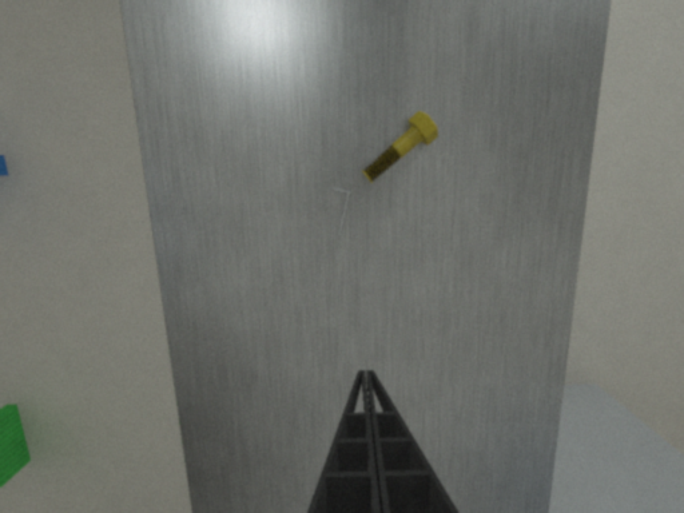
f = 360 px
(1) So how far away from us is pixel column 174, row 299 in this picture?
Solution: 0.459 m
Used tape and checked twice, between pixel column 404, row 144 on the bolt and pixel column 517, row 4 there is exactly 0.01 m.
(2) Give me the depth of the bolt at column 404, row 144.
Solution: 0.393 m
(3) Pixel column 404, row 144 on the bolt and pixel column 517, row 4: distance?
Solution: Roughly 0.192 m. The 0.01 m figure must have the wrong number or unit.
